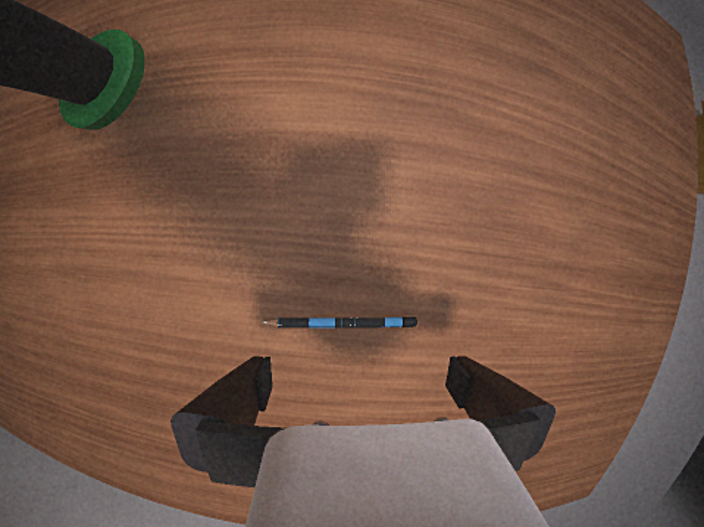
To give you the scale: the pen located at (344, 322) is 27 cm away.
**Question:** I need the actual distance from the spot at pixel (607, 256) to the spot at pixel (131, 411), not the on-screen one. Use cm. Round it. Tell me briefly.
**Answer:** Straight line: 60 cm.

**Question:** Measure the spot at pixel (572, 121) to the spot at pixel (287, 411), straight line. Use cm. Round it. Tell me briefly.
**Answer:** 42 cm

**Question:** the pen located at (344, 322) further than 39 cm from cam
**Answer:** no

